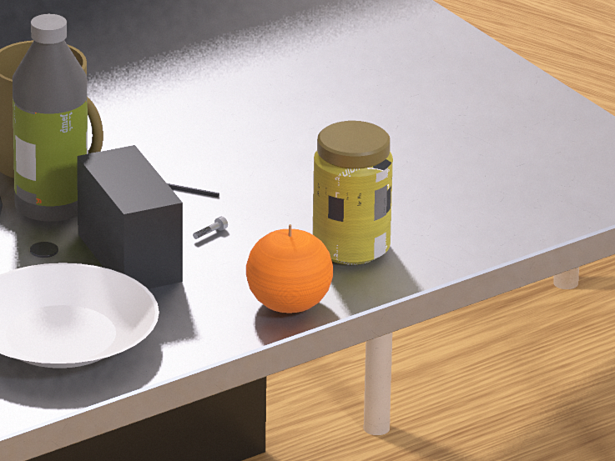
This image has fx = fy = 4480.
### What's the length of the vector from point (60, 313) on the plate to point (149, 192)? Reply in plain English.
The 3D distance between point (60, 313) on the plate and point (149, 192) comes to 0.13 m.

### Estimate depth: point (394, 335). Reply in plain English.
Point (394, 335) has a depth from the camera of 4.94 m.

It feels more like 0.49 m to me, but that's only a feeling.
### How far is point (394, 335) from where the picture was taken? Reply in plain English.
Point (394, 335) sits 4.94 m from the camera.

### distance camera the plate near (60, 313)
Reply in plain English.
Relative to the camera, the plate near (60, 313) sits at a depth of 3.68 m.

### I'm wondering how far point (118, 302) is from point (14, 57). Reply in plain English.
The 3D distance between point (14, 57) and point (118, 302) comes to 0.32 m.

